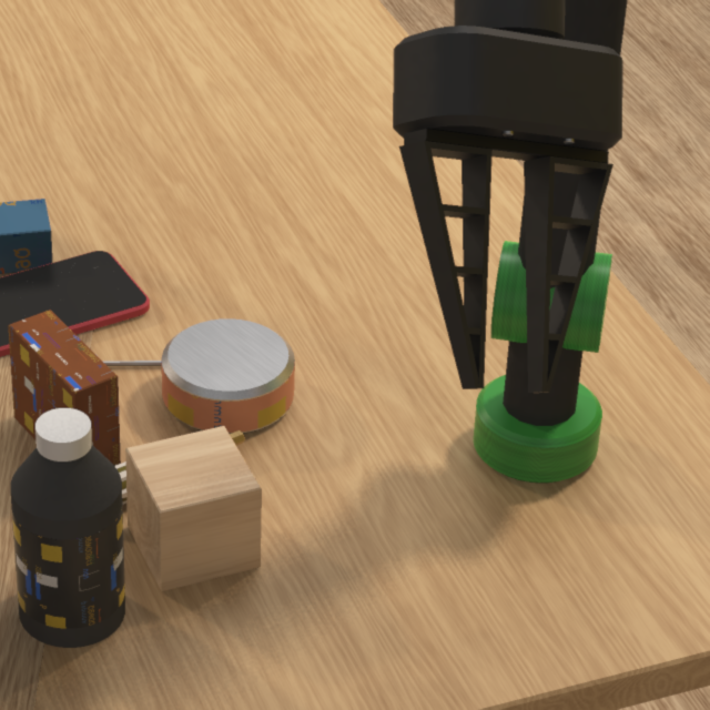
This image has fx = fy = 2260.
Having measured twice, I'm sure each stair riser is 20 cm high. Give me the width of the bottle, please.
6 cm

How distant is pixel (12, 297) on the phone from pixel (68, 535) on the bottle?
34 cm

